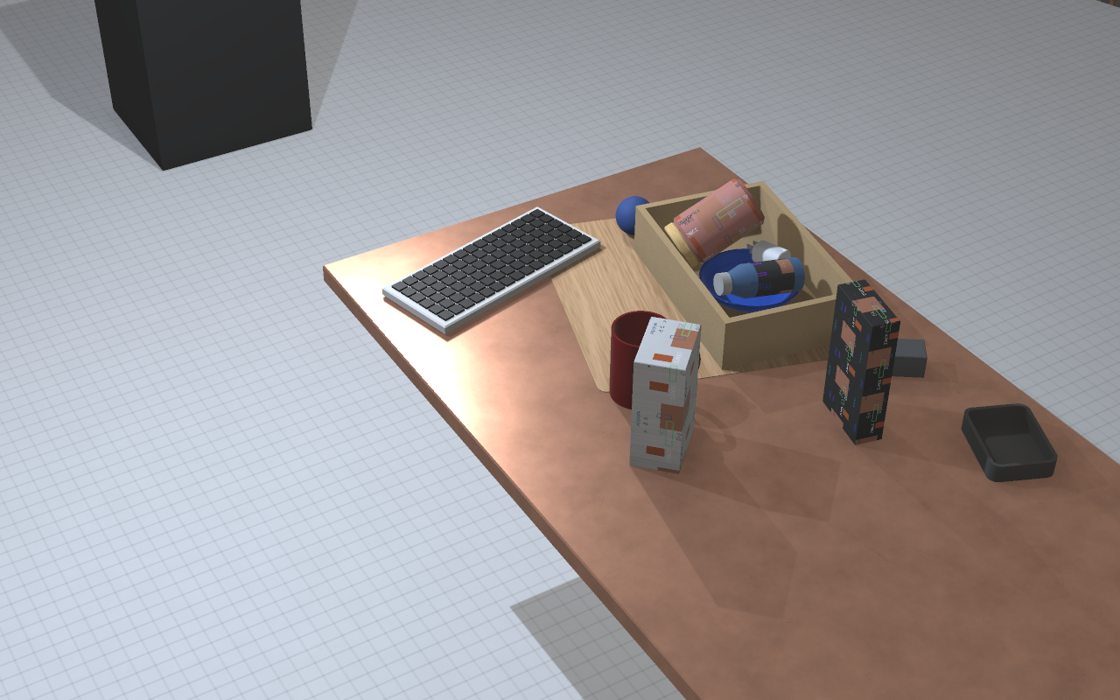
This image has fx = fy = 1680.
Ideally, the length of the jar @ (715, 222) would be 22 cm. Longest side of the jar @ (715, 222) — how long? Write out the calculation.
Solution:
Distance ≈ 228.7 cm
Edges: (677, 248), (752, 198)
Size in pixels = sqrt((752 - 677)^2 + (248 - 198)^2) = 90 px
True size = distance * size in pixels / focal length = 228.7 * 90 / 1680 = 12.3 cm
